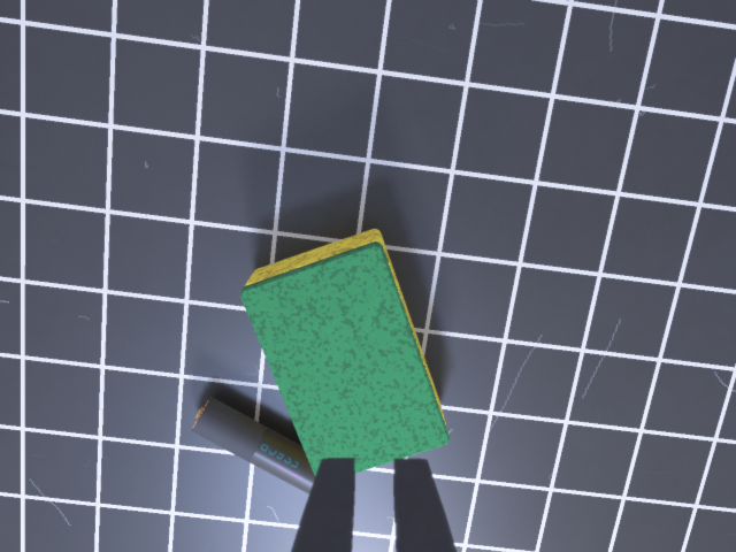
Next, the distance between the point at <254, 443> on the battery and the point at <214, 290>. Approximately 0.074 meters.
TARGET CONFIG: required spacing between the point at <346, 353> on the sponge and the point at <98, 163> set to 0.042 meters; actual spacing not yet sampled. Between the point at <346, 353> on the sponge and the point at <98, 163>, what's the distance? Approximately 0.139 meters.
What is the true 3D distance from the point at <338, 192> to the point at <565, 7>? Approximately 0.124 meters.
